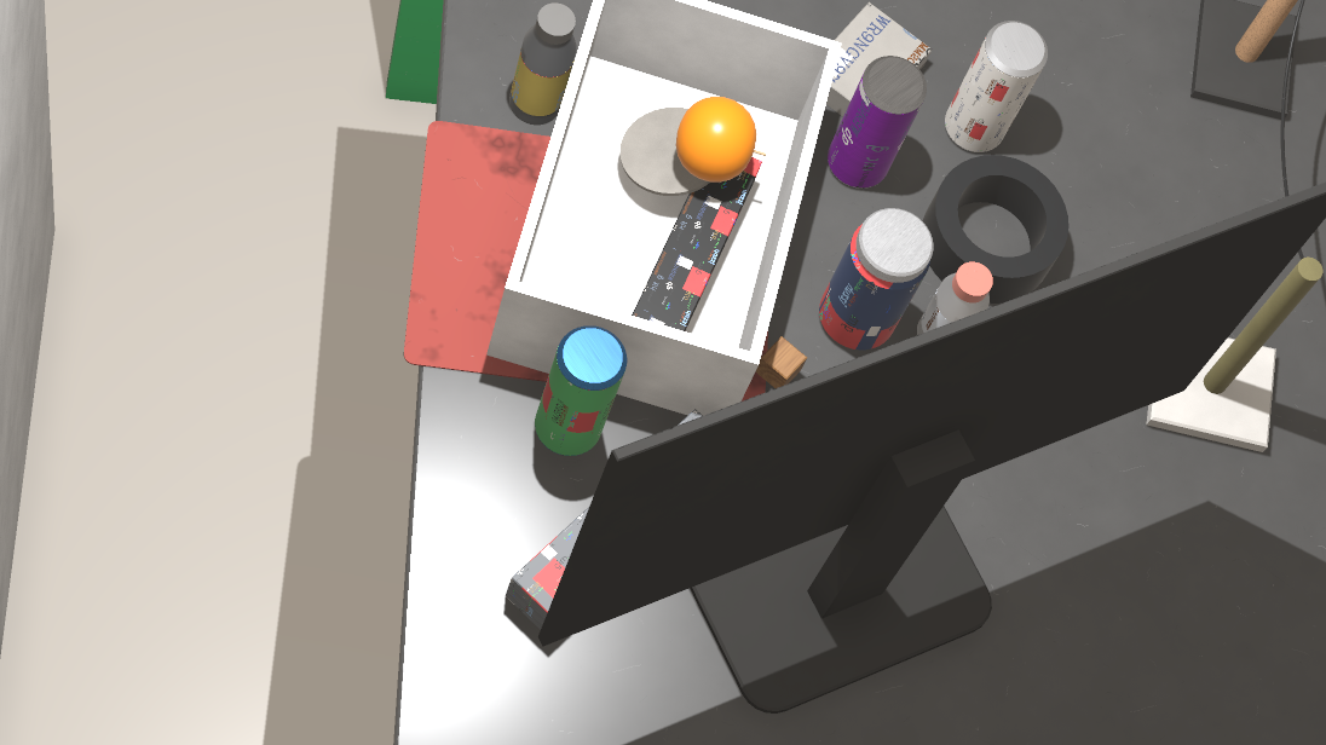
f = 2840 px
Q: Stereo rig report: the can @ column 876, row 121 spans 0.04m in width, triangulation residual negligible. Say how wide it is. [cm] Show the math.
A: Real span ≈ 4.0 cm, as given
No estimate is needed, so the answer is 4.0 cm.
